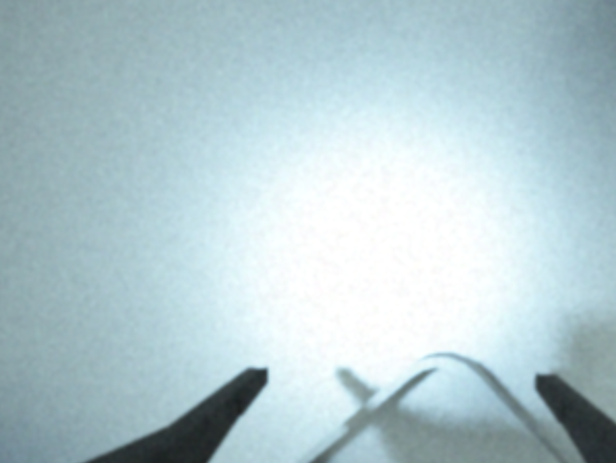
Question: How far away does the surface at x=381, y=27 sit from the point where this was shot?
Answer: 239 mm.

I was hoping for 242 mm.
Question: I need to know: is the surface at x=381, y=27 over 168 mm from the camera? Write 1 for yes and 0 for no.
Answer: 1

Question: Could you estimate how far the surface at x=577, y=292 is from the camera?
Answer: 190 mm.

